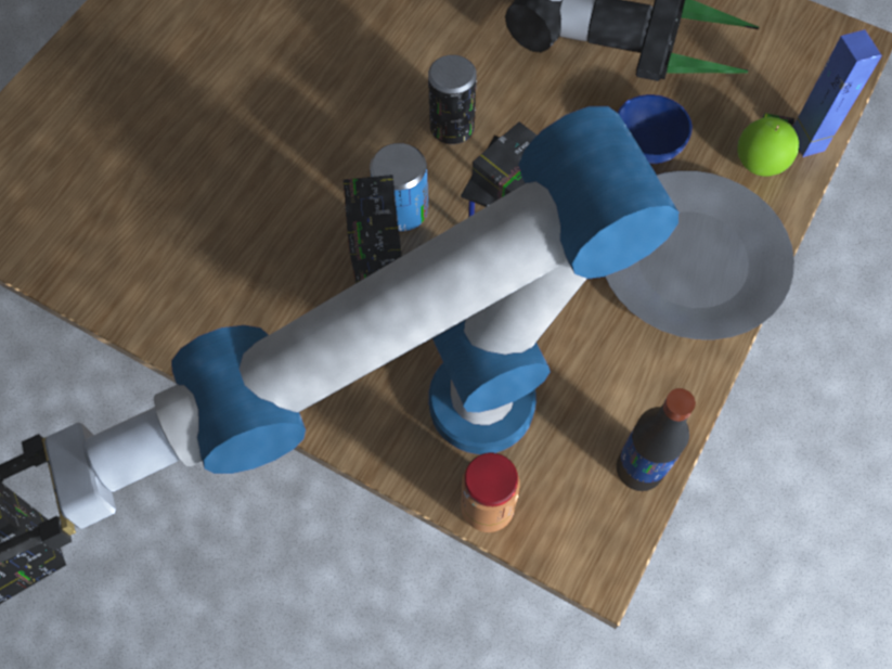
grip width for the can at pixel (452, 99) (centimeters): 6
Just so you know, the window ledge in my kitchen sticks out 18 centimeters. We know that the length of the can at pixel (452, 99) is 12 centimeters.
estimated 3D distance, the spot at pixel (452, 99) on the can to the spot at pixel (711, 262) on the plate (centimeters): 40
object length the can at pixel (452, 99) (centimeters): 12
